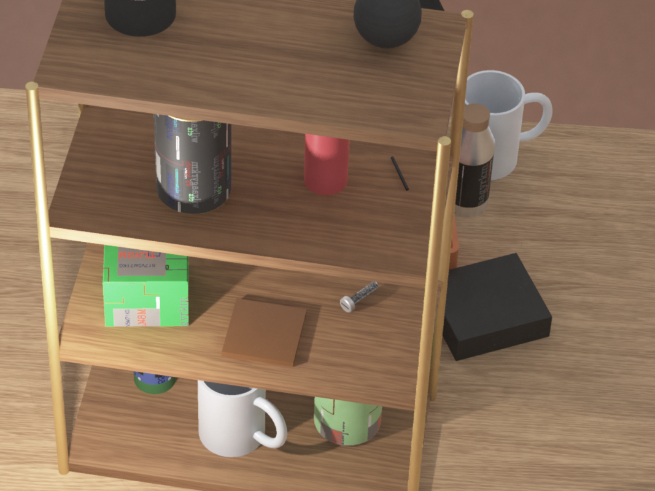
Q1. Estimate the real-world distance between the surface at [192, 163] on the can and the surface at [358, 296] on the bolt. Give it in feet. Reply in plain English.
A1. A string stretched from the surface at [192, 163] on the can to the surface at [358, 296] on the bolt would measure 1 ft.

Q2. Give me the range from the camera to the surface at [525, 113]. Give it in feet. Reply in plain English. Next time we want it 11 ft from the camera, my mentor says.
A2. In camera coordinates, the surface at [525, 113] has a depth of 12 ft.

